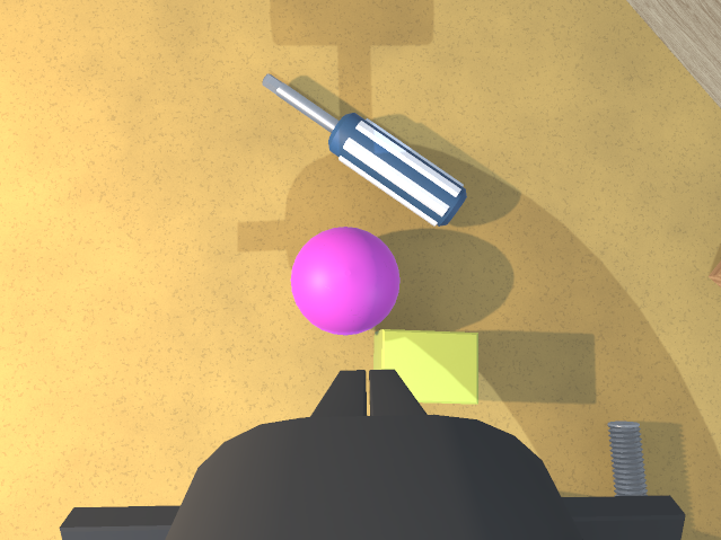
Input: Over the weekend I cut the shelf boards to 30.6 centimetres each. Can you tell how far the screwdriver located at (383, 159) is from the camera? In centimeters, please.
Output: ~27.8 centimetres.
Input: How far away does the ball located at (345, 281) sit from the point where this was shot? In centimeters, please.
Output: ~23.8 centimetres.
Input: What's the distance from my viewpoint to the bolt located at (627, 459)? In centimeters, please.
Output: ~27.1 centimetres.
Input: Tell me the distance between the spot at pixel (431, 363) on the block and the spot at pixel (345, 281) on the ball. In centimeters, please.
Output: ~5.5 centimetres.
